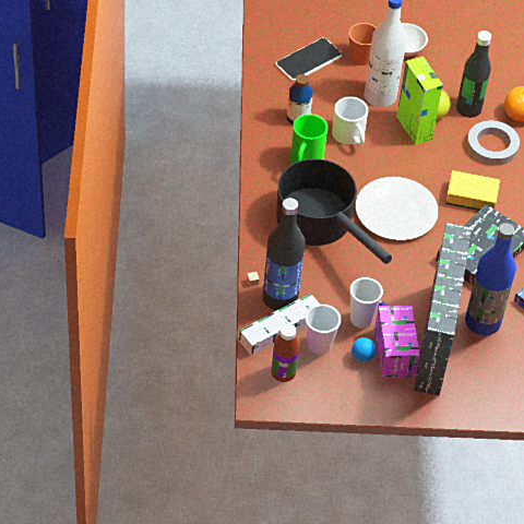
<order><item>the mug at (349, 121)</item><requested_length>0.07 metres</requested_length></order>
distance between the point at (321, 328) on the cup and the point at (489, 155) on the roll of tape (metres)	0.63
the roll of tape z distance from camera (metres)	3.97
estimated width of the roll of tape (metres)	0.12
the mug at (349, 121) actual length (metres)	0.1
